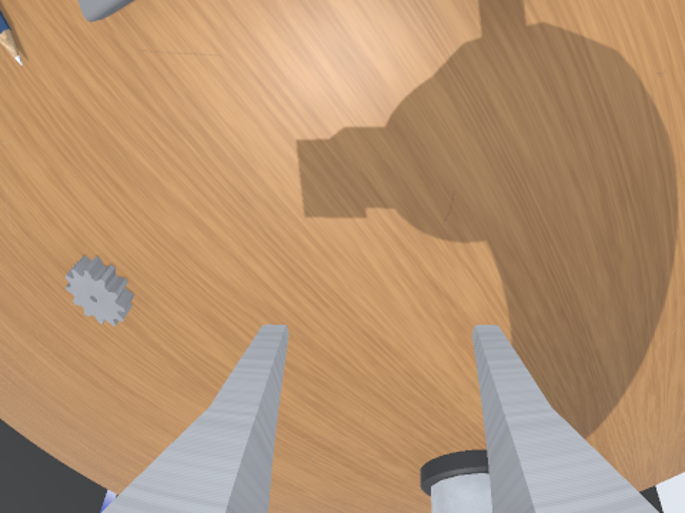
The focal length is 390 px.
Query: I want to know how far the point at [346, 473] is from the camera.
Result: 34.5 cm
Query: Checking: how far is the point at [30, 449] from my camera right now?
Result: 97.8 cm
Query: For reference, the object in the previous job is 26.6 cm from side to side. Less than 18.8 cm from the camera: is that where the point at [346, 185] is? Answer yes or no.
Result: yes
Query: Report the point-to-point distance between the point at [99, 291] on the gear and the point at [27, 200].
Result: 7.3 cm
